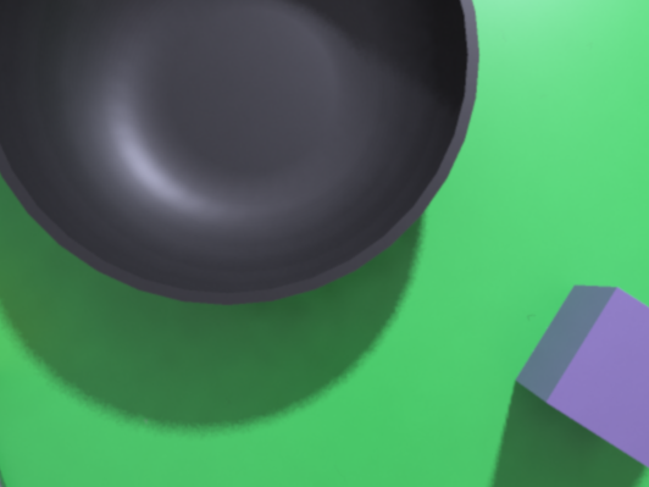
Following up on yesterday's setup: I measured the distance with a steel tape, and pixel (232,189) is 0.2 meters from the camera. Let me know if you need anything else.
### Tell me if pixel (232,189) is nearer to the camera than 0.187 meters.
No

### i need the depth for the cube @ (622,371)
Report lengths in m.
Depth: 0.158 meters.

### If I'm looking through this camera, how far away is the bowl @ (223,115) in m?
0.201 meters from the camera.

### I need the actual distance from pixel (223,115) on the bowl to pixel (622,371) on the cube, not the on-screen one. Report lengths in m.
Straight line: 0.137 meters.

